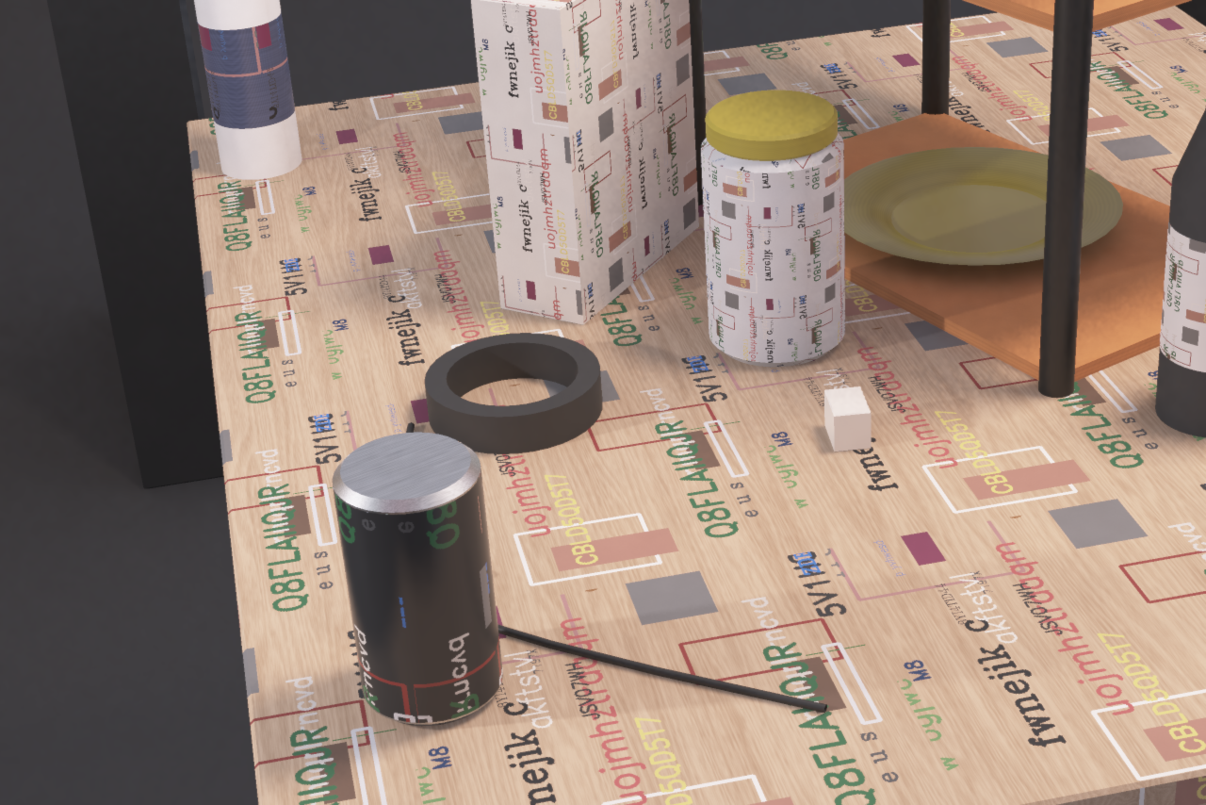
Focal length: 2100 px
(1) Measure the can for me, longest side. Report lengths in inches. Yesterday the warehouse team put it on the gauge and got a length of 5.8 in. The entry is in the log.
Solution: 5.8 in
